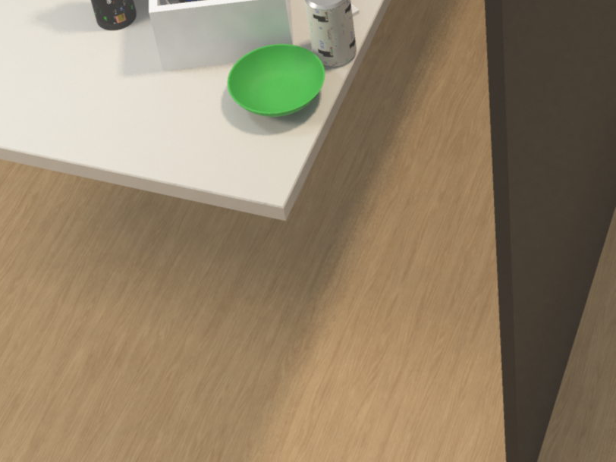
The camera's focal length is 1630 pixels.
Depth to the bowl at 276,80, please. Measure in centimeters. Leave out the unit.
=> 242
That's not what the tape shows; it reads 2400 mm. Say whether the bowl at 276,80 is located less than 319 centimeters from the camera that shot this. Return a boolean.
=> True
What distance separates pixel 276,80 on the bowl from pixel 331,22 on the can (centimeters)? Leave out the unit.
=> 13
